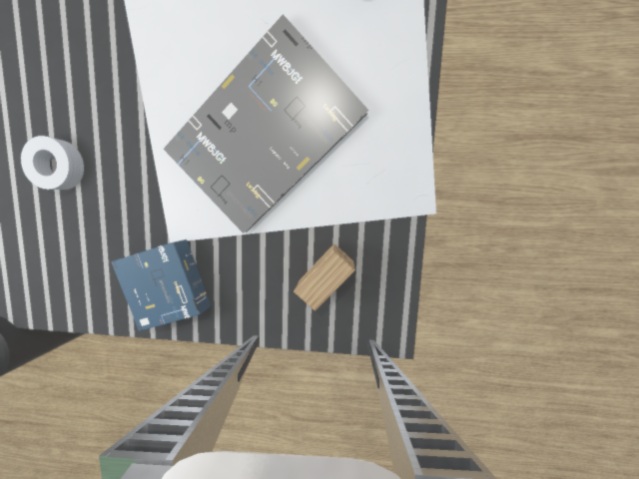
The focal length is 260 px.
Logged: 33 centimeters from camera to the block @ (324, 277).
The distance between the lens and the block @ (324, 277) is 33 centimeters.
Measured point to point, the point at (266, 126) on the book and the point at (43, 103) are 34 centimeters apart.
